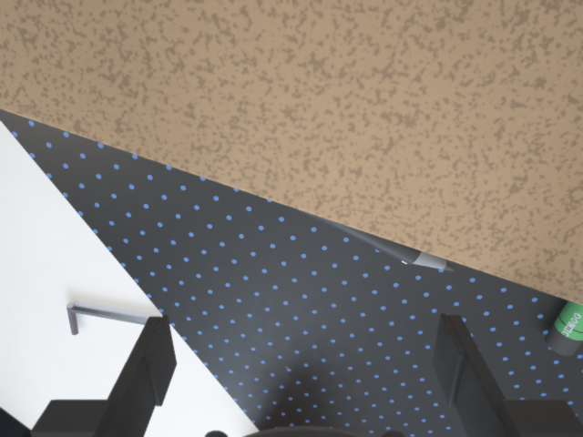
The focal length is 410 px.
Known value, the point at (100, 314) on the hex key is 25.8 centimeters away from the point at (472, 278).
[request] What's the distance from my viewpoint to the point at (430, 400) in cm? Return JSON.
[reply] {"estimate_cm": 31.2}
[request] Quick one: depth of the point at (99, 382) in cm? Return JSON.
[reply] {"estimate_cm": 35.2}
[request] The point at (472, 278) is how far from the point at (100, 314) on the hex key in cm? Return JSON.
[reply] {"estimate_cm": 25.8}
